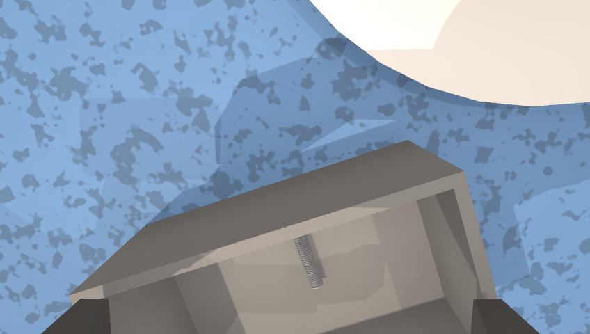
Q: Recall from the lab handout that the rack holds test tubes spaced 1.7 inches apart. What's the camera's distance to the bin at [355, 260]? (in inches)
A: 7.6 inches
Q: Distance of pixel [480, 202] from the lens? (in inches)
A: 7.5 inches
